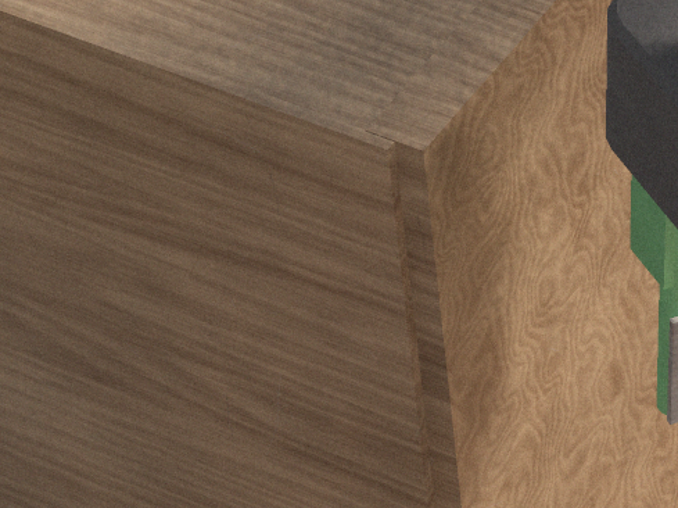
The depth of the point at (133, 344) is 1.3 meters.
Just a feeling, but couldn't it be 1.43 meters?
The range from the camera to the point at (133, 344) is 1.3 meters.
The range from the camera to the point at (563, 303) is 1.29 meters.
